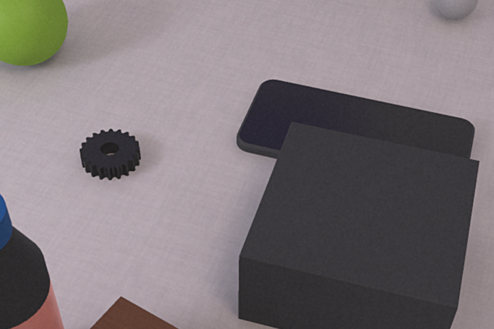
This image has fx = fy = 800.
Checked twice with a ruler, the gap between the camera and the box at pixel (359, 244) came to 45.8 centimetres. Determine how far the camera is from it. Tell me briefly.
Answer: The camera is 45.8 centimetres from the box at pixel (359, 244).
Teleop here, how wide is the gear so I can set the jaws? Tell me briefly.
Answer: 4.2 centimetres wide.
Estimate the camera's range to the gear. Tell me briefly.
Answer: 56.9 centimetres from the camera.
